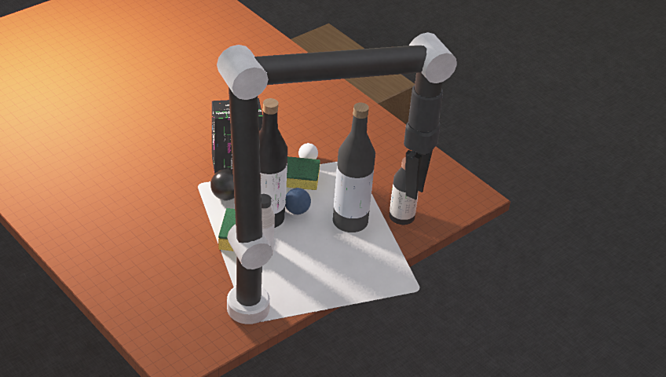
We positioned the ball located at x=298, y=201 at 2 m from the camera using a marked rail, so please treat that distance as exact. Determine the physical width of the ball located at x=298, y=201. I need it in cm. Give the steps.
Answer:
Depth = 200.0 cm (your figure)
Edges: (285, 201), (310, 201)
Size in pixels = 310 - 285 = 25 px
Focal length ~ 1220 px
Real size = depth * size in pixels / focal length = 200.0 * 25 / 1220 = 4.1 cm
